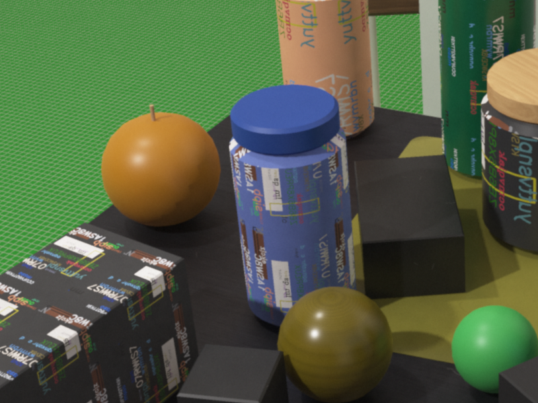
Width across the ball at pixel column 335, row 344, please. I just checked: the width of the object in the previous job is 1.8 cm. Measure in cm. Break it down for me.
Distance from the camera ≈ 59.7 cm
Edges: (284, 360), (389, 327)
Size in pixels = sqrt((389 - 284)^2 + (360 - 327)^2) = 110 px
Focal length ≈ 1240 px
True size = distance from the camera * size in pixels / focal length = 59.7 * 110 / 1240 = 5.3 cm
